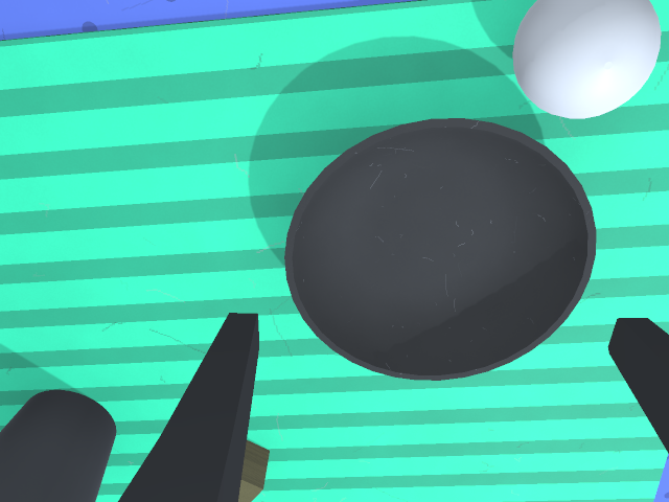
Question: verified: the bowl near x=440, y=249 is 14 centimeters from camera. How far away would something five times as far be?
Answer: 70 centimeters

